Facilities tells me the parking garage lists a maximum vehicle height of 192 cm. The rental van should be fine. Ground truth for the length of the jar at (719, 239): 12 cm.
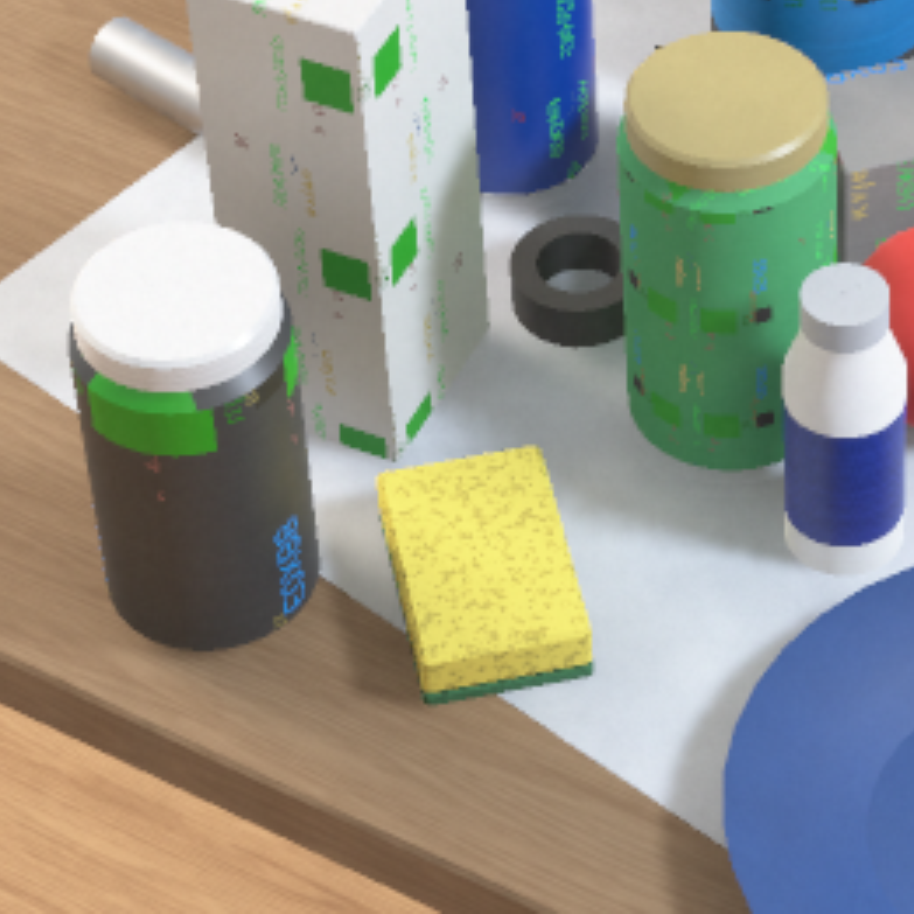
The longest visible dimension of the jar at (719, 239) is 12 cm.
